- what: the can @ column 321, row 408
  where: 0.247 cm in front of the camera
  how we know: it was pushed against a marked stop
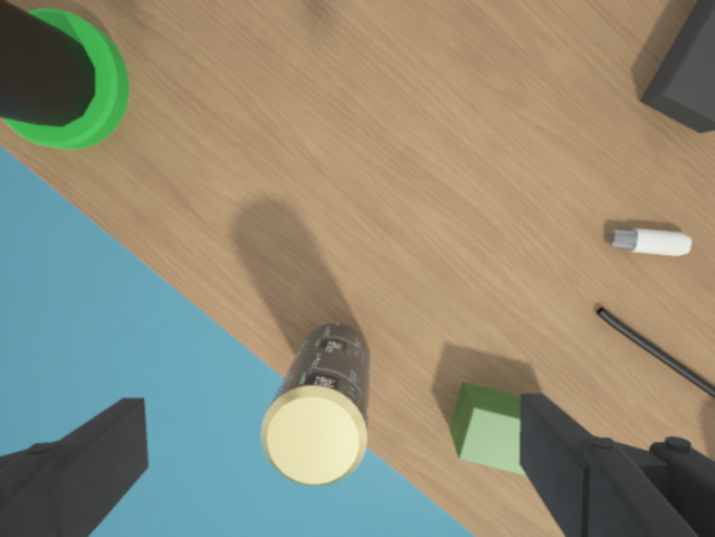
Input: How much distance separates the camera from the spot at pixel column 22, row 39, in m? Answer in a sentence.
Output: The spot at pixel column 22, row 39 sits about 0.268 metres away.
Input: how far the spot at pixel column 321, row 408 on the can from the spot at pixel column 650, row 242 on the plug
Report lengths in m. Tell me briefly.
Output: It comes to 0.255 metres.
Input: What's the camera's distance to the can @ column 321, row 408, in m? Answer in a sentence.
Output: Roughly 0.247 metres. The 0.247 cm figure must have the wrong number or unit.
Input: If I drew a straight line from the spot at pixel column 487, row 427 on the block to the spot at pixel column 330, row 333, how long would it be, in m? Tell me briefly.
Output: Somewhere around 0.121 metres.
